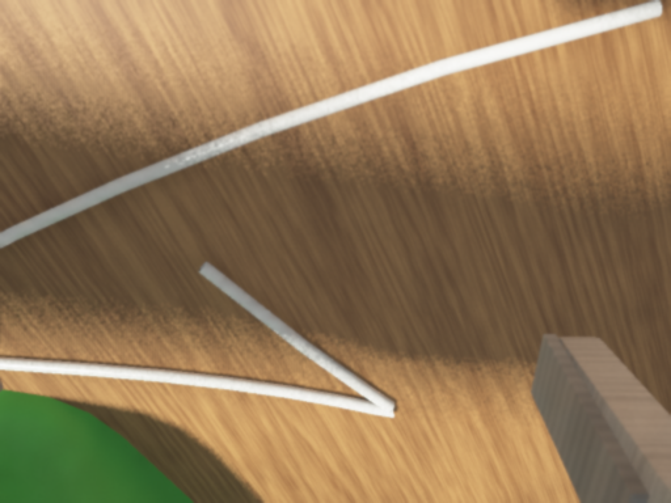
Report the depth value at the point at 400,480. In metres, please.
0.178 meters
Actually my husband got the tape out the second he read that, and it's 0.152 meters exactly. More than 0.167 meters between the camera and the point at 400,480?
No
